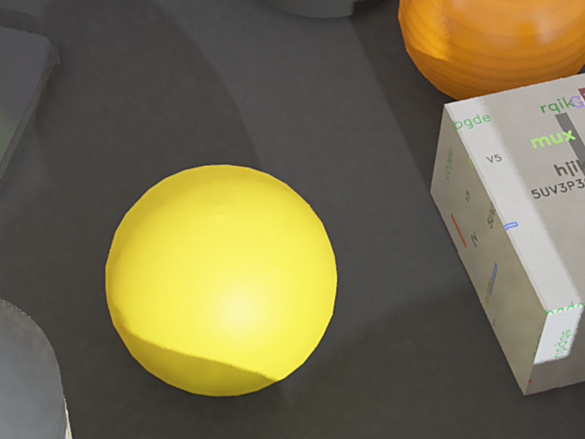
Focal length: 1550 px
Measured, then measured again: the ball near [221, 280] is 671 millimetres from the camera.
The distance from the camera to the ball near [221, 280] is 671 millimetres.
